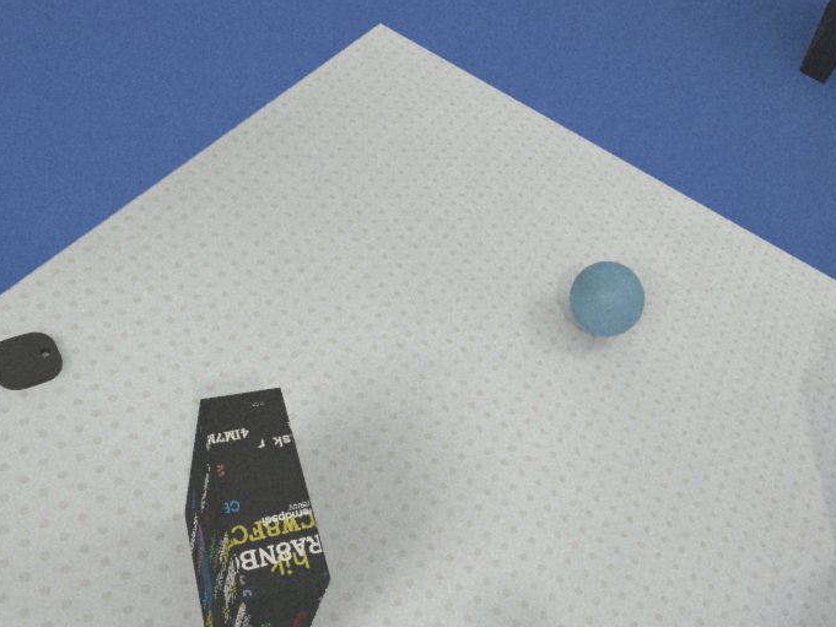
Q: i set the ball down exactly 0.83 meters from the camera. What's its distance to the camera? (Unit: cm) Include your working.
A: Depth ≈ 83.0 cm (given)
There's nothing to calculate: the depth is 83.0 cm.
